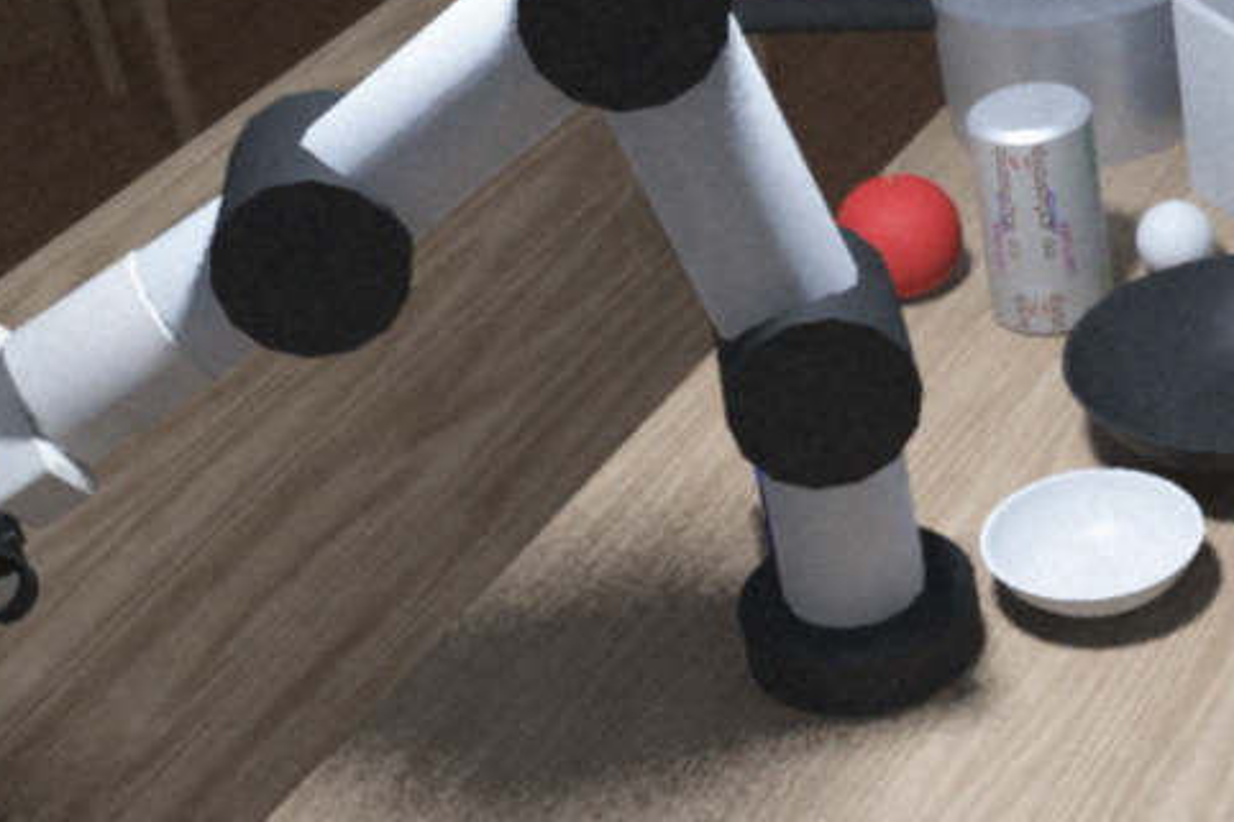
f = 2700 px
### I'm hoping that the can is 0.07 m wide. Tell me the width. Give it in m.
0.06 m

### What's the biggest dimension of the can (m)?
0.13 m

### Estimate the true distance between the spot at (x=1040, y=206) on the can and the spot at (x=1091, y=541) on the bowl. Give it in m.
0.21 m

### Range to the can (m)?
1.4 m

